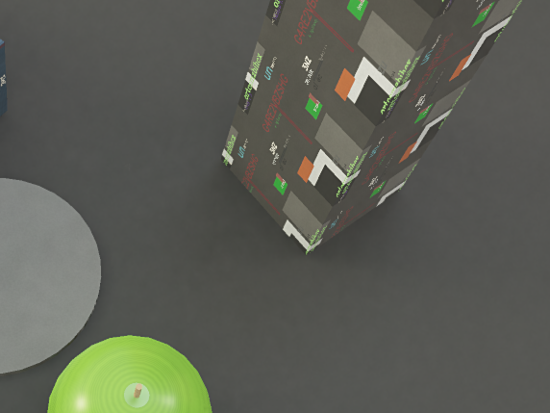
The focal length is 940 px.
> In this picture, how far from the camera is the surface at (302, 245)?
49 centimetres, roughly.
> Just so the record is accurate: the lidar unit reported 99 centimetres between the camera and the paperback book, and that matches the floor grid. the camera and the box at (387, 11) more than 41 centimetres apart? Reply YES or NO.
NO
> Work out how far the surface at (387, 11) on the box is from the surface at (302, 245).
Around 17 centimetres, point to point.
